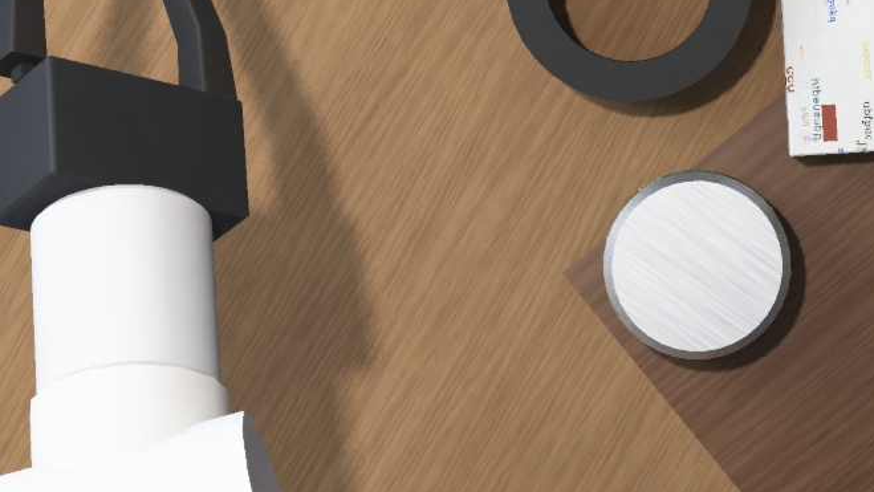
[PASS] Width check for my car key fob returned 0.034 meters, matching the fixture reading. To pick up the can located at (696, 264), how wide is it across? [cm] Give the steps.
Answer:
Depth ≈ 203.2 cm
Edge pixels: (604, 264), (789, 264)
Span in pixels = 789 - 604 = 185 px
Focal length ≈ 4500 px
Physical span = depth * span in pixels / focal length = 203.2 * 185 / 4500 = 8.4 cm
